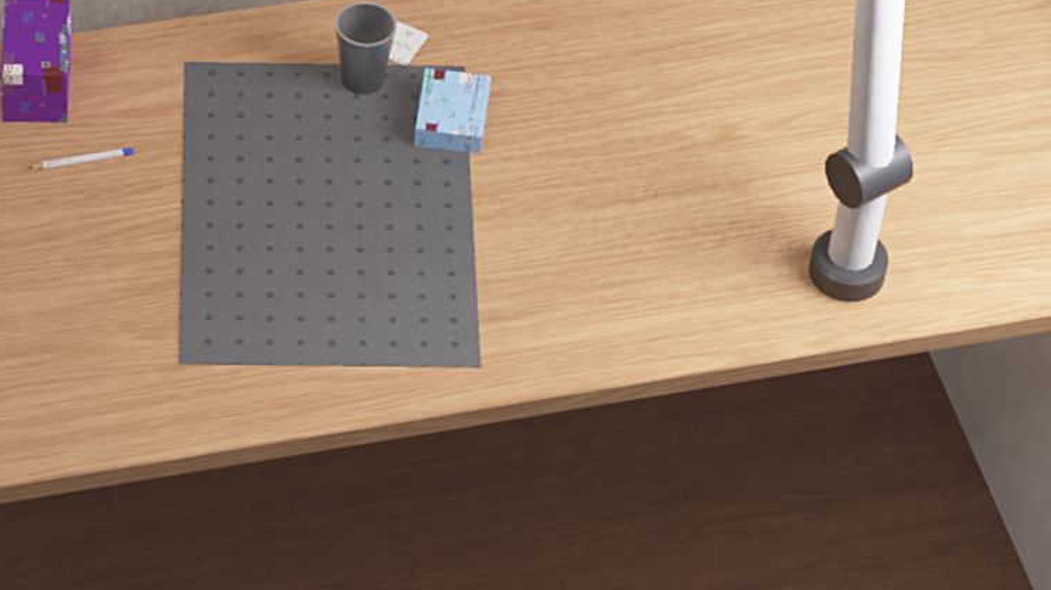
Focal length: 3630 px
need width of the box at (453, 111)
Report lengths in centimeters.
7cm wide.
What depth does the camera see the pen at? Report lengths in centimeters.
Roughly 379cm from the viewpoint.
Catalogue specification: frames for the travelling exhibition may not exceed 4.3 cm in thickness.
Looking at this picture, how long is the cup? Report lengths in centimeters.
around 10cm
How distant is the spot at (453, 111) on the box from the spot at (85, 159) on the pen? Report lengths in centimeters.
They're about 39cm apart.
